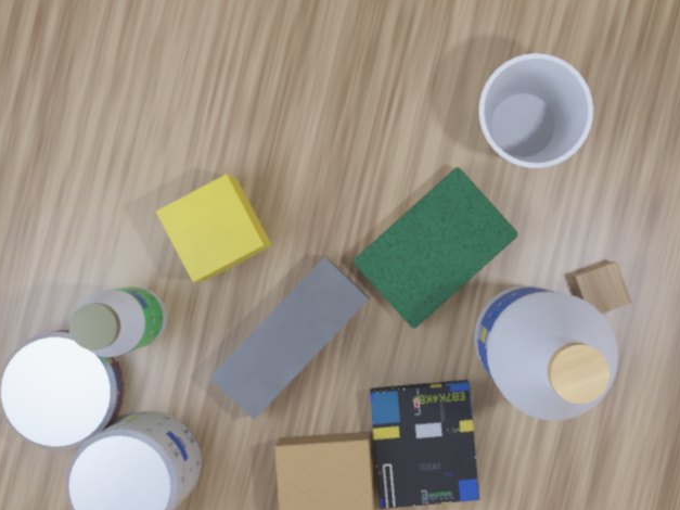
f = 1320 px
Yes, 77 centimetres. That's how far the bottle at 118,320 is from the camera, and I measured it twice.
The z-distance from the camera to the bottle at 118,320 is 77 centimetres.
